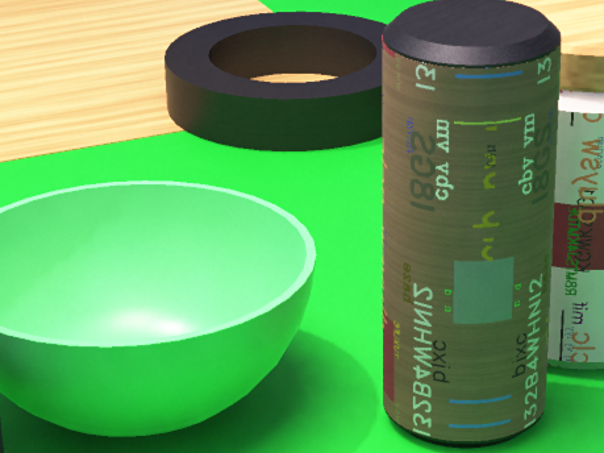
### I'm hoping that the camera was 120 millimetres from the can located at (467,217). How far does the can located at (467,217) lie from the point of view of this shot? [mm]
The range from the camera to the can located at (467,217) is 564 mm.

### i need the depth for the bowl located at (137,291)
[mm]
Along the camera's viewing axis, the bowl located at (137,291) is 671 mm out.

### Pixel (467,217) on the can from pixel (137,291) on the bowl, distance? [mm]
A string stretched from pixel (467,217) on the can to pixel (137,291) on the bowl would measure 153 mm.

